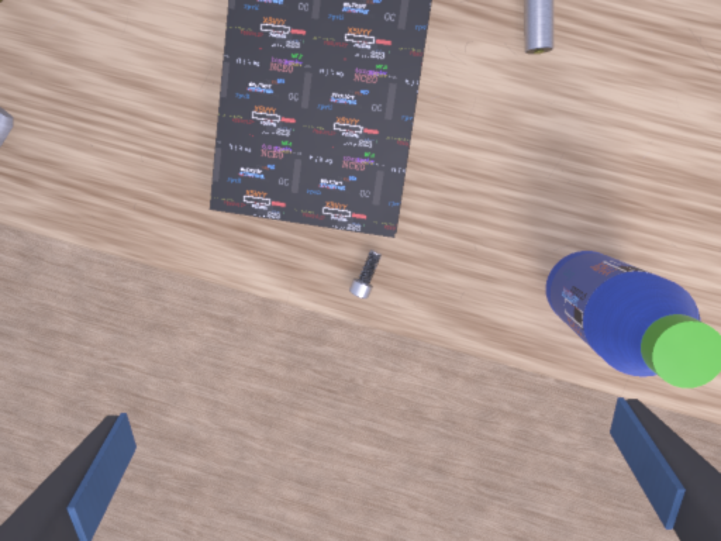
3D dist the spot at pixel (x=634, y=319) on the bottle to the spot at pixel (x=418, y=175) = 178 mm
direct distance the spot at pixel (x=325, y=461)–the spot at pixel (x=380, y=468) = 132 mm
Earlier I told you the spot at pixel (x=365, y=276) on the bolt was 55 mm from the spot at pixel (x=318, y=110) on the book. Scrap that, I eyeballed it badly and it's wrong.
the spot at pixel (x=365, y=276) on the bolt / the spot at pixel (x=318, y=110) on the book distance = 118 mm
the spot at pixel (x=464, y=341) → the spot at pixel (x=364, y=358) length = 853 mm
